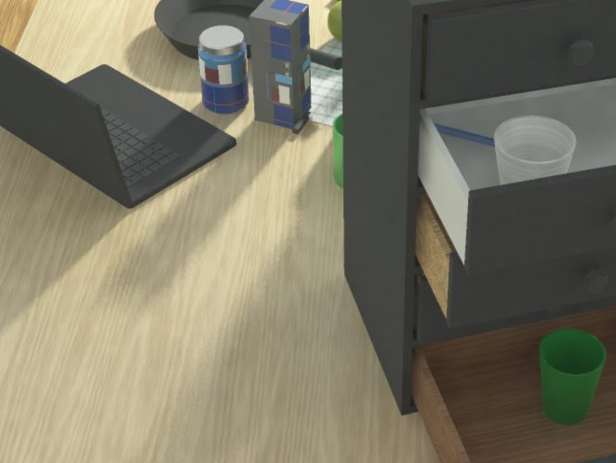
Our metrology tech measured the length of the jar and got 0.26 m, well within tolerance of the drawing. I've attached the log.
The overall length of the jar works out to 0.26 m.
